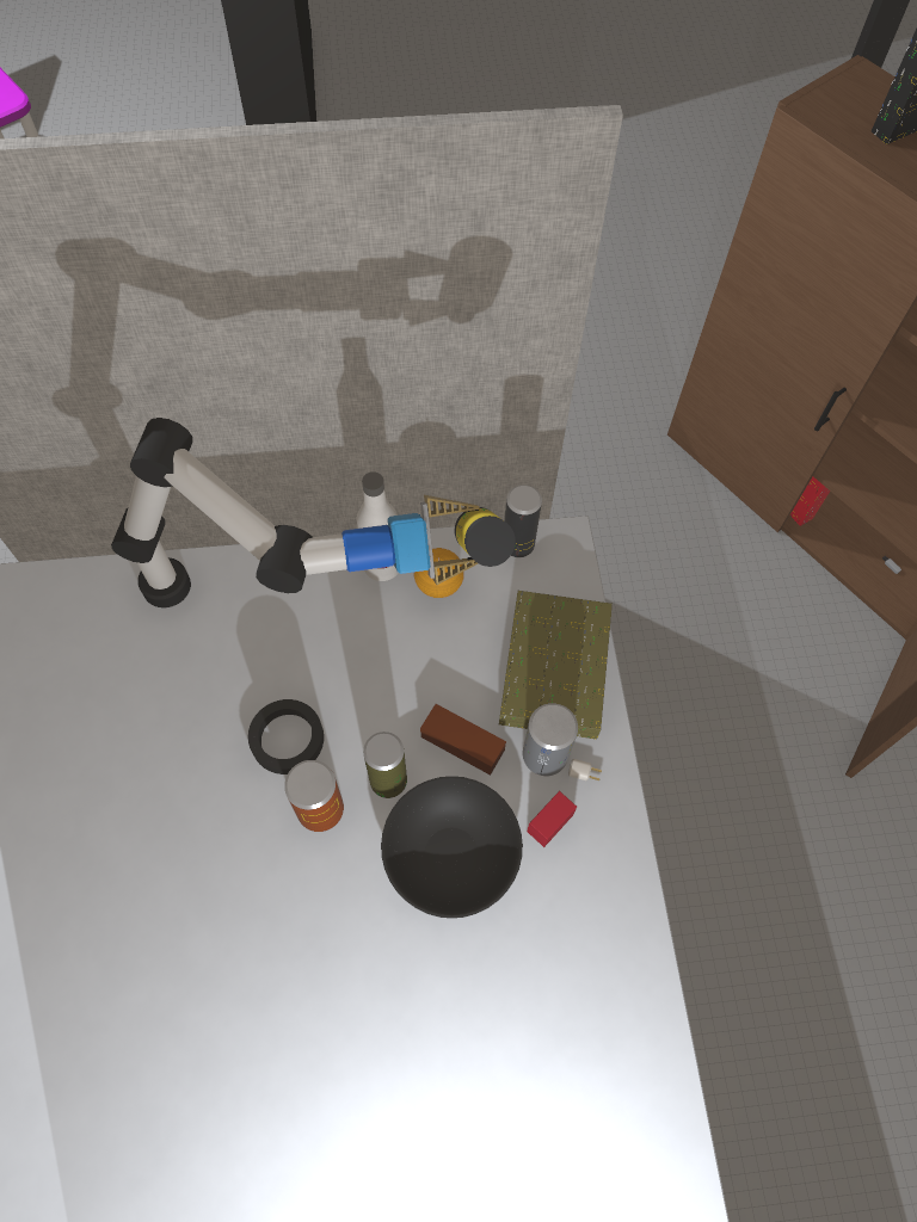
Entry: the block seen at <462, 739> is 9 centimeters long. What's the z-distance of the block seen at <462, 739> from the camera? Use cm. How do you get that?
Actual size ≈ 9.0 cm (from the question)
Edges: (426, 719), (498, 758)
Size in the image = √((498 − 426)² + (758 − 719)²) = 82 px
Focal length ≈ 950 px
Depth = focal length × actual size / size in the image = 950 × 9.0 / 82 = 104.3 cm
